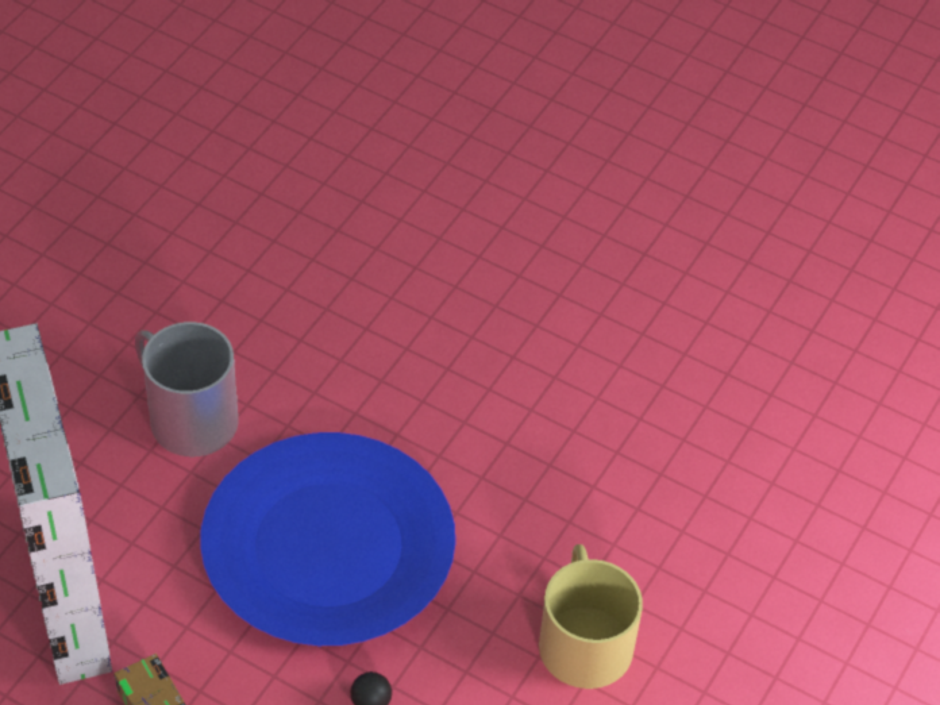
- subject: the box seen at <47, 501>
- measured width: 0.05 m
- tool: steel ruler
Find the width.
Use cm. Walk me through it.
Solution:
Physical size ≈ 5.0 cm (given)
So the width is 5.0 cm.
